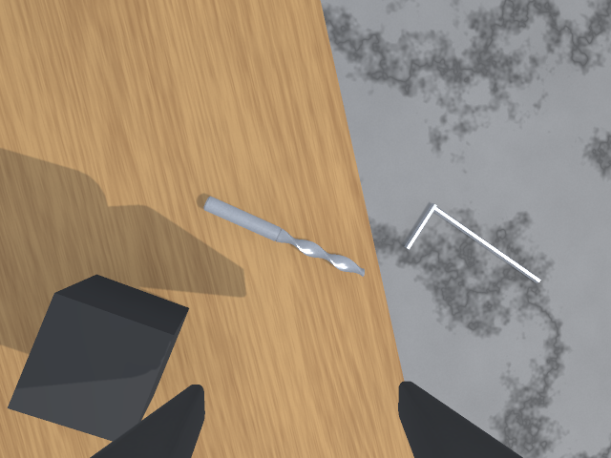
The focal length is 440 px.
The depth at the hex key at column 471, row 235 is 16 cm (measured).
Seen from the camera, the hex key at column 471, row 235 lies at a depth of 16 cm.
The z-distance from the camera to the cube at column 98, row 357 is 11.6 cm.
